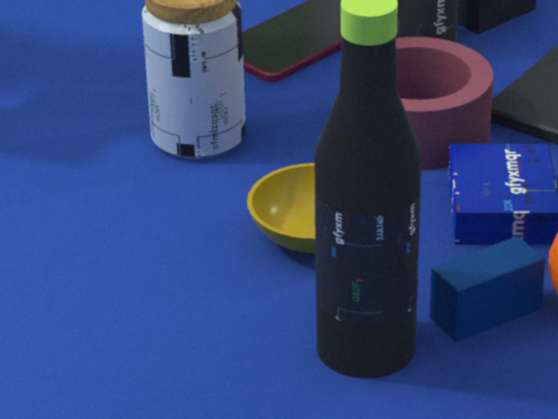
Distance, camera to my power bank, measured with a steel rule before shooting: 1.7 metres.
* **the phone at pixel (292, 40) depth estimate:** 1.34 metres
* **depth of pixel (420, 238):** 1.13 metres
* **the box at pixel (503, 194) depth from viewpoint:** 1.12 metres
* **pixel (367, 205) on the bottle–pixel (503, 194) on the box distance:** 0.21 metres
